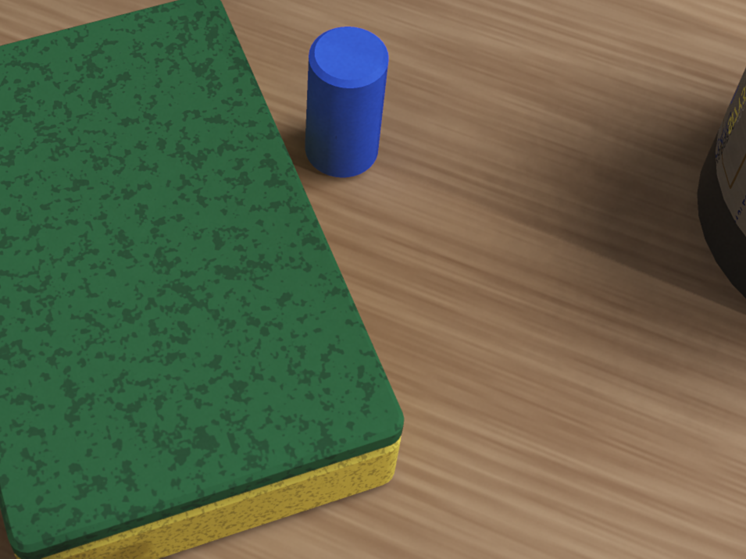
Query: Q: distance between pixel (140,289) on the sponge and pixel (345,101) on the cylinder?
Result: 58 mm
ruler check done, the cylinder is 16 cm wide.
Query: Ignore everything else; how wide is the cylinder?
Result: That 16 cm doesn't fit this picture. I'd estimate 16 mm.
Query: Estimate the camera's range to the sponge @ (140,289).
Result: 262 mm
